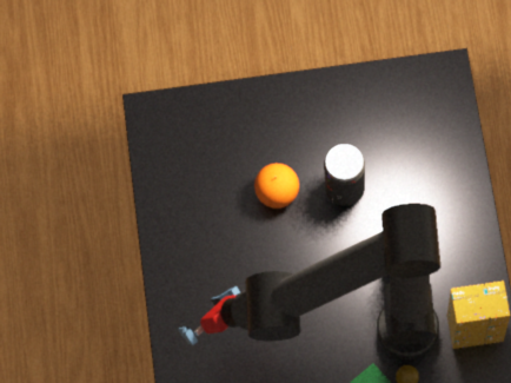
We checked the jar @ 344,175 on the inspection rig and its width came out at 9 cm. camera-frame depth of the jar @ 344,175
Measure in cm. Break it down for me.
True size = 9.0 cm (from the question)
Opposite edges: (325, 175), (364, 175)
Apparent size = 364 - 325 = 39 px
Focal length ≈ 1740 px
Depth = focal length × true size / apparent size = 1740 × 9.0 / 39 = 401.5 cm
